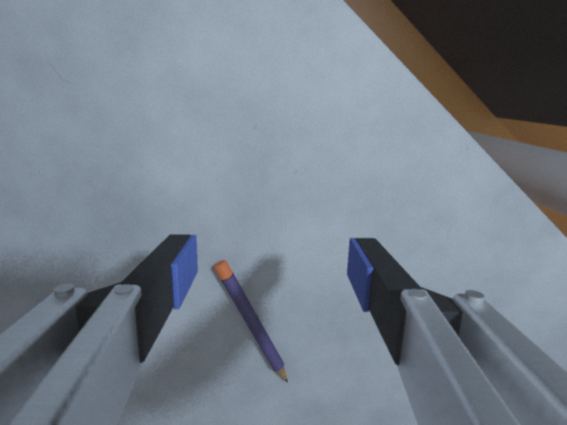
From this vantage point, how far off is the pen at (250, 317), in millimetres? 235mm.
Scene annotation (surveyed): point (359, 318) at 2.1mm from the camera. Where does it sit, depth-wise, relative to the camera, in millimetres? That 2.1mm doesn't fit this picture. I'd estimate 249mm.
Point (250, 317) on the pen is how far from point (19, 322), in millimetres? 167mm.
